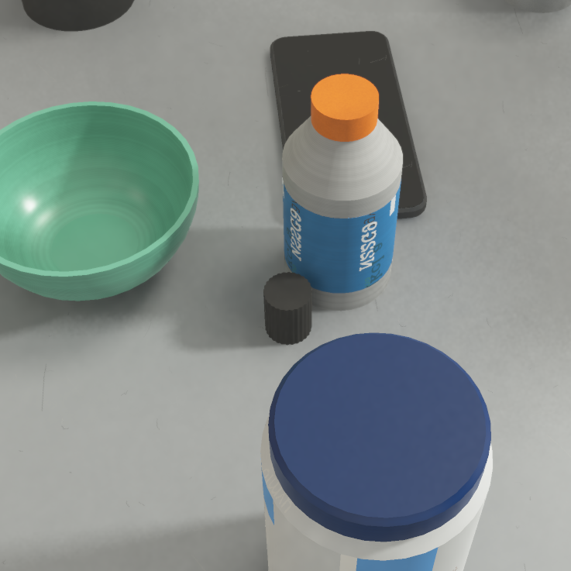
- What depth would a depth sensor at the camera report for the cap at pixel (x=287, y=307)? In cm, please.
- 49.4 cm
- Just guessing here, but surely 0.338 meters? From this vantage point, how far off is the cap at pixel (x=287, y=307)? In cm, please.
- 49.4 cm
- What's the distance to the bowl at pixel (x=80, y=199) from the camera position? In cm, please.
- 57 cm
